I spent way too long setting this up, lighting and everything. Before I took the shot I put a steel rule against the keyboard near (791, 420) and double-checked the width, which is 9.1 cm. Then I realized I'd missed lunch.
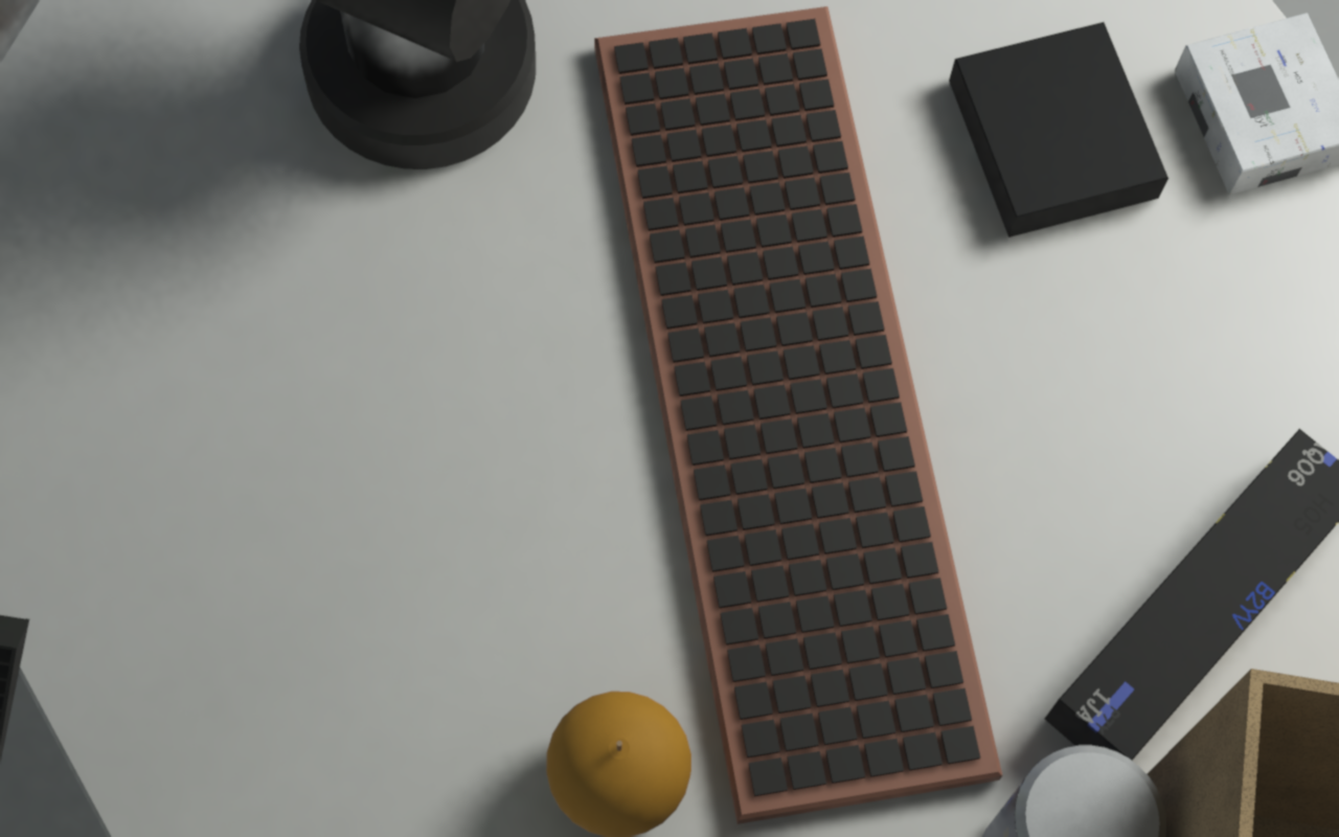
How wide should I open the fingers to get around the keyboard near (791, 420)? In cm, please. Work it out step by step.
Physical size = 9.1 cm (from the question)
Answer: 9.1 cm
